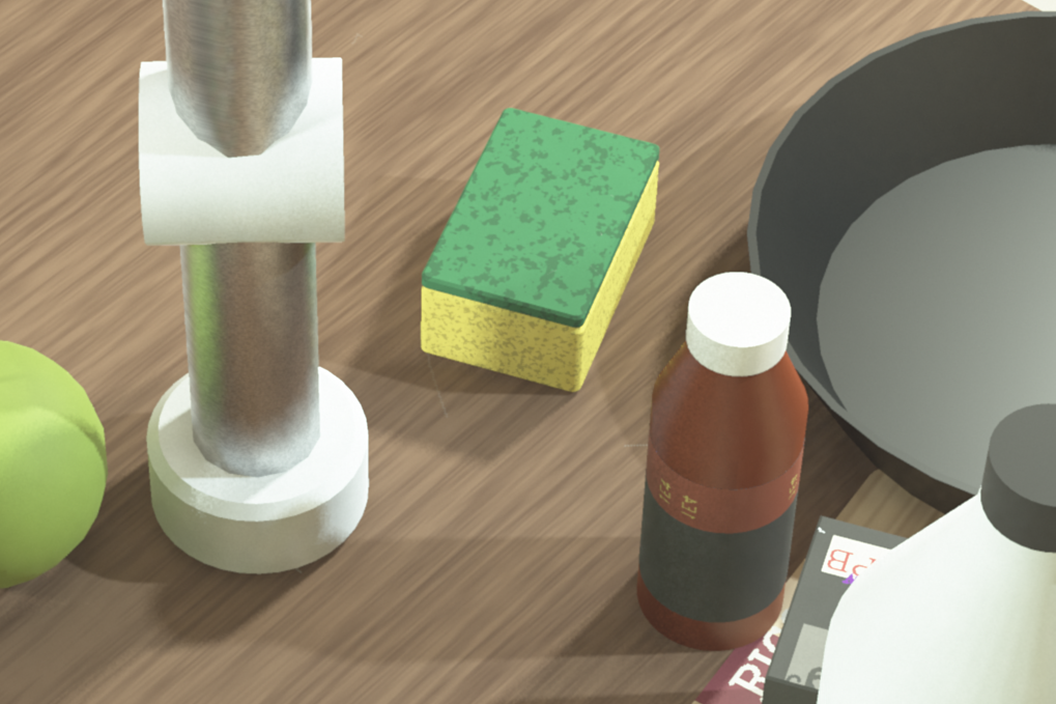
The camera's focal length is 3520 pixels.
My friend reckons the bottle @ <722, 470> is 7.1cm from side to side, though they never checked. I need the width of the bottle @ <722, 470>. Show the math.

Depth ≈ 107.7 cm
Edge pixels: (647, 454), (800, 469)
Apparent size = √((800 − 647)² + (469 − 454)²) = 154 px
Actual size = depth × apparent size / focal length = 107.7 × 154 / 3520 = 4.7 cm
